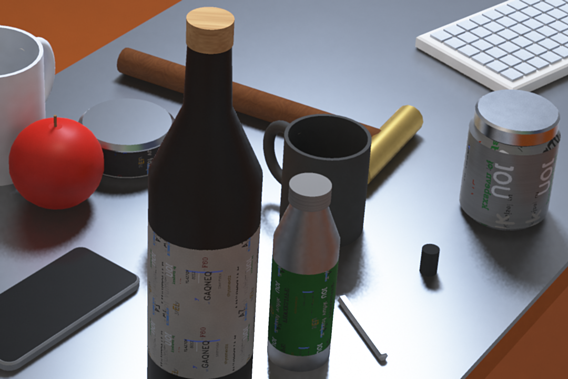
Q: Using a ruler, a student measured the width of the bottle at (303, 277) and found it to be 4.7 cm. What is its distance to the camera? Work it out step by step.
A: Actual size = 4.7 cm (as stated)
Edge pixels: (271, 269), (337, 274)
Size in pixels = sqrt((337 - 271)**2 + (274 - 269)**2) = 66 px
Focal length ~ 1630 px
Depth = focal length * actual size / size in pixels = 1630 * 4.7 / 66 = 116.1 cm
